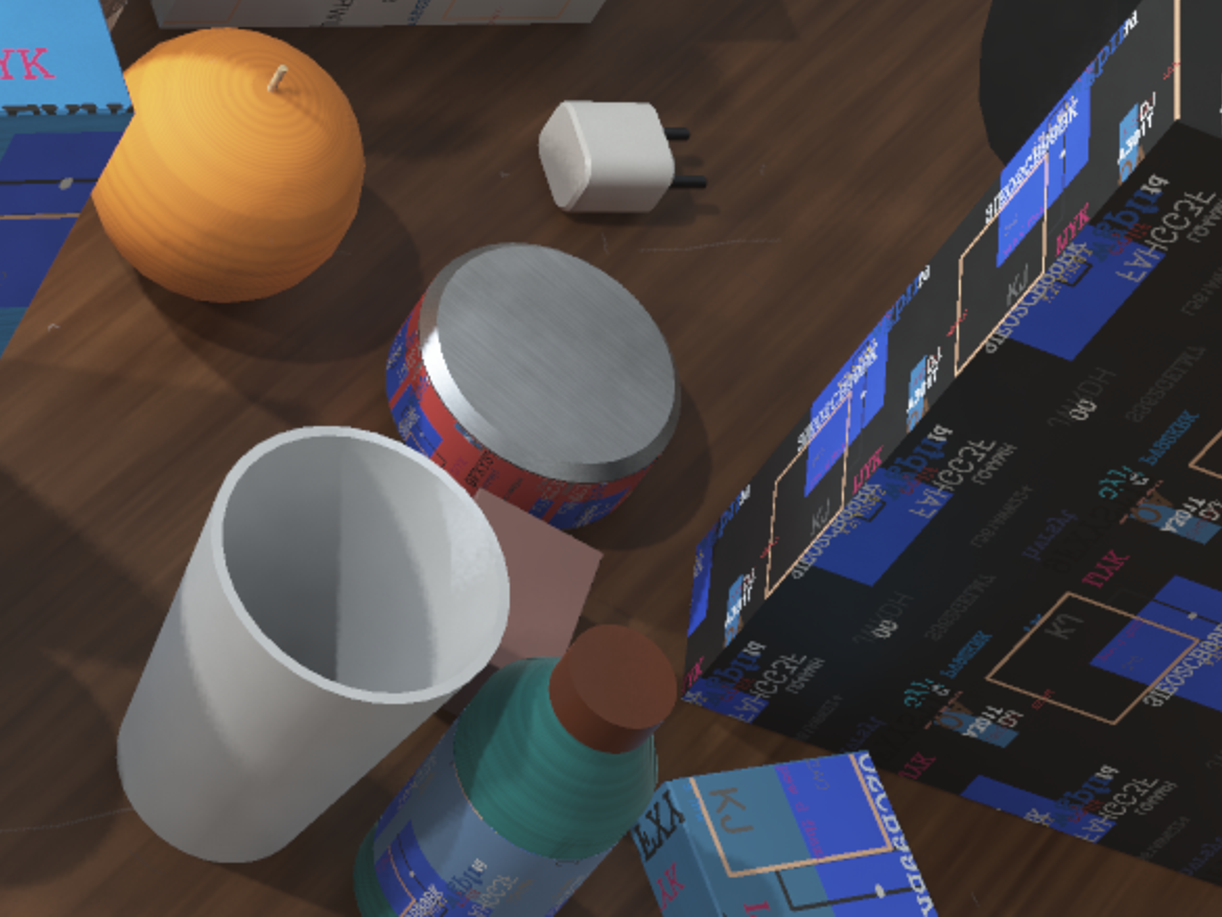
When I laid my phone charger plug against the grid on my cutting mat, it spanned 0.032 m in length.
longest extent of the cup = 0.123 m
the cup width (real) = 0.075 m
